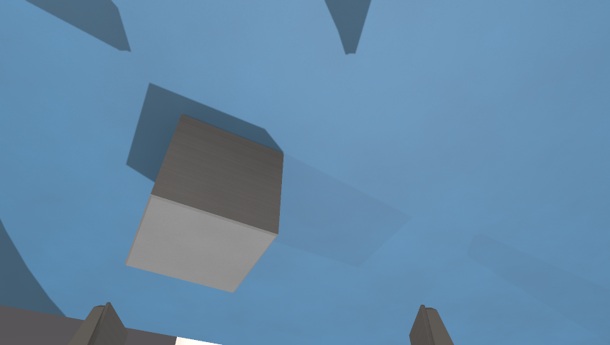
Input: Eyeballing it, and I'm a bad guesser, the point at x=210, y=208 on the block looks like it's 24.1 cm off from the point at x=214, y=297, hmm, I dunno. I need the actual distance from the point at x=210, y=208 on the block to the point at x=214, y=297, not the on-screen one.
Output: approx. 18.3 cm
